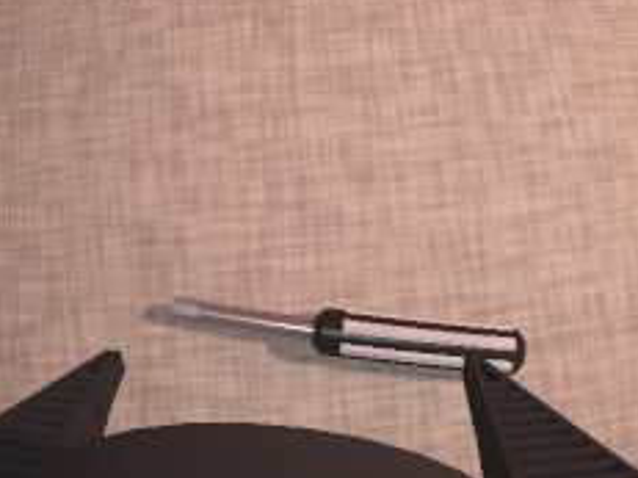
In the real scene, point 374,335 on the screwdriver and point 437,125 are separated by 85 mm, point to point.
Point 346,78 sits 242 mm from the camera.
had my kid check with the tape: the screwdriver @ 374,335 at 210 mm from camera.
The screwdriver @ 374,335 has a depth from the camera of 210 mm.
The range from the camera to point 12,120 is 245 mm.
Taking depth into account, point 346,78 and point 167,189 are 82 mm apart.
